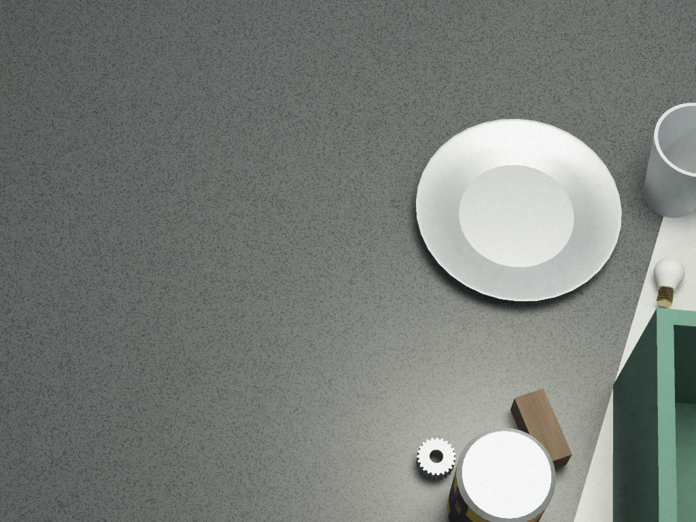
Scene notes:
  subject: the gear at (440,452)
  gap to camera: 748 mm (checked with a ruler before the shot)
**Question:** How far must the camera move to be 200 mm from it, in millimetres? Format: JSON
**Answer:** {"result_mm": 548}

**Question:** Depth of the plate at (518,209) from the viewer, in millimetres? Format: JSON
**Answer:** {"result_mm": 825}

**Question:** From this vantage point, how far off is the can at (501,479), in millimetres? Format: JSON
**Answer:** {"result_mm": 670}

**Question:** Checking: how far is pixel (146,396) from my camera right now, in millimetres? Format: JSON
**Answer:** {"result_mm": 775}

